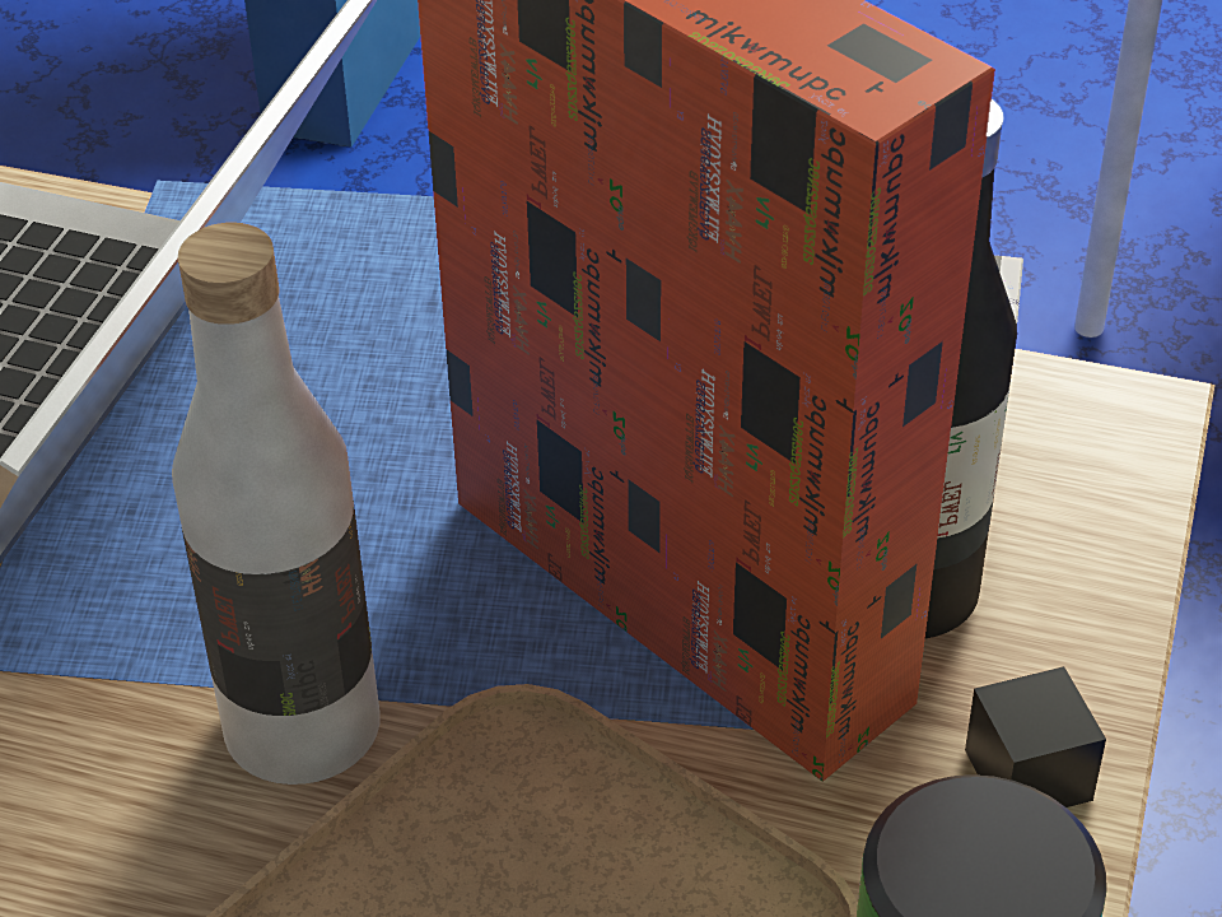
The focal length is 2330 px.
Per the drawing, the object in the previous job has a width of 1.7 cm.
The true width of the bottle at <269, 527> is 5.8 cm.
